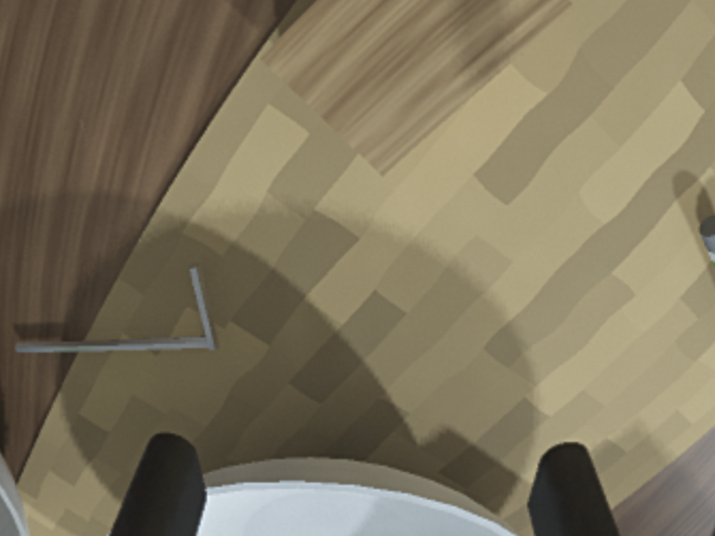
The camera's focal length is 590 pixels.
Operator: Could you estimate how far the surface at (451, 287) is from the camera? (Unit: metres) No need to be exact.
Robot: 0.18 m.
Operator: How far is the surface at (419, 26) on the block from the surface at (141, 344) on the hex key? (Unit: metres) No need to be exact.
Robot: 0.14 m.
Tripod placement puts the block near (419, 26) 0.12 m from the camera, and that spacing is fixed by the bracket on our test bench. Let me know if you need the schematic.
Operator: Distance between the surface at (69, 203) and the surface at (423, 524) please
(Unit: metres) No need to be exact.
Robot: 0.19 m.
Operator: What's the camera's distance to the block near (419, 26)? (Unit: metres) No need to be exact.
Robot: 0.12 m.
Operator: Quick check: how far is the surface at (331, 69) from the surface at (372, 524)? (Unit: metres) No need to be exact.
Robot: 0.19 m.
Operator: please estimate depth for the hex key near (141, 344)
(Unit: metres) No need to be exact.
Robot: 0.19 m.
